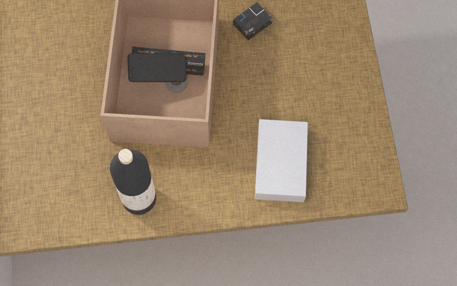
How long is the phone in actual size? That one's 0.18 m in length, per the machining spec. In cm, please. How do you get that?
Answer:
Real size = 18.0 cm (given)
Answer: 18.0 cm
